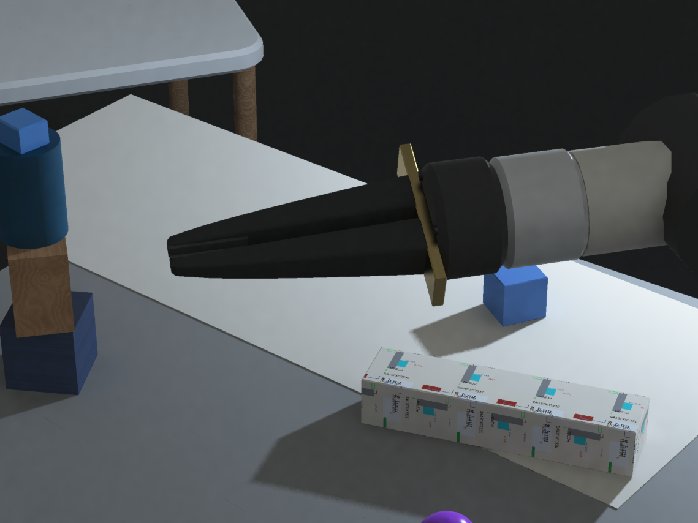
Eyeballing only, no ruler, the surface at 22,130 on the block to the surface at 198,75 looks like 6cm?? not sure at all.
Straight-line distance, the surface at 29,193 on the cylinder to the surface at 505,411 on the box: 36cm.
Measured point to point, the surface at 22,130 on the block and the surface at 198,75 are 108cm apart.
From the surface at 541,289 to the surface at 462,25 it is 214cm.
